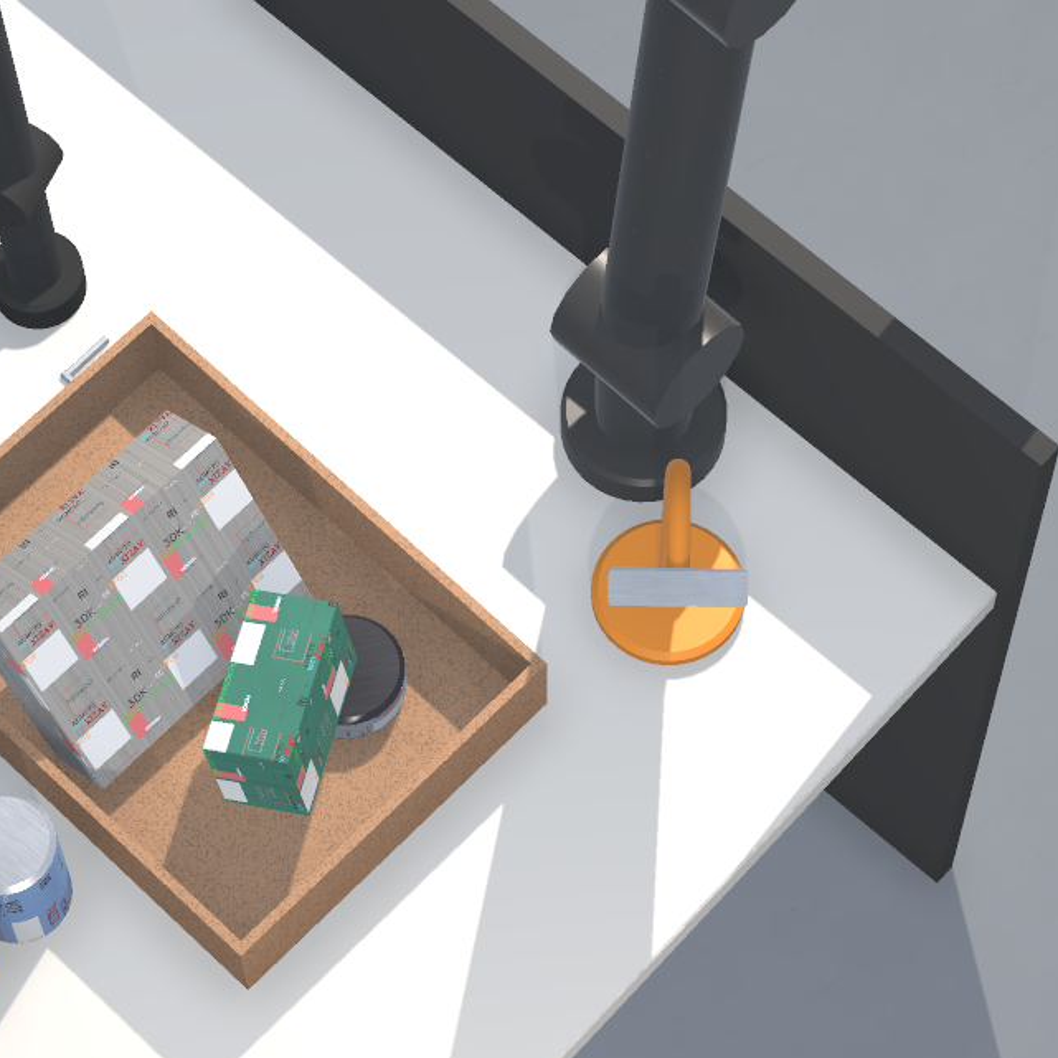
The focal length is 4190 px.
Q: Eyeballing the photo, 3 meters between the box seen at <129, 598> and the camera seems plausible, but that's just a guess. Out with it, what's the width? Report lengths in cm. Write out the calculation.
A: Distance ≈ 292.2 cm
Edge pixels: (19, 703), (250, 495)
Size in pixels = √((250 − 19)² + (703 − 495)²) = 311 px
Real size = distance × size in pixels ÷ focal length = 292.2 × 311 ÷ 4190 = 21.7 cm
